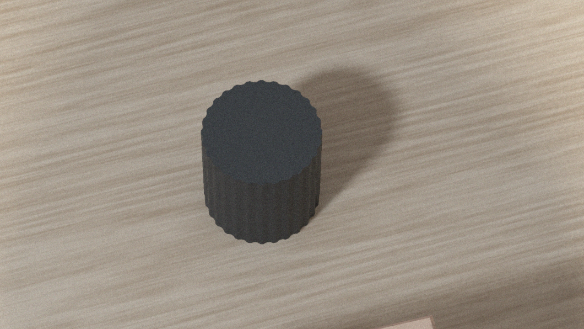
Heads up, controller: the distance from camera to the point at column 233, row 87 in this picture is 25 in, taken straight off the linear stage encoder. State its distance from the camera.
From what you told me, 25 in.
